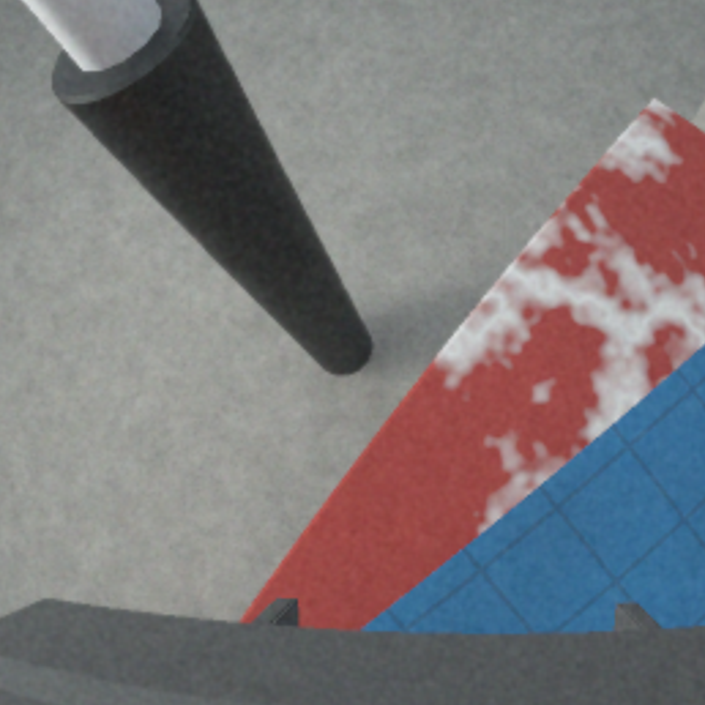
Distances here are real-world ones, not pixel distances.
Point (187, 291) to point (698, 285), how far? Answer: 34.2 inches
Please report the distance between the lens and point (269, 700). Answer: 1.8 inches
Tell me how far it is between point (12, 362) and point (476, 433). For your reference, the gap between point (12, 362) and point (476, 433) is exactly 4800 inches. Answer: It looks closer to 42.9 inches, so I'd double-check that 4800 inches.
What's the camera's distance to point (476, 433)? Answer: 7.6 inches
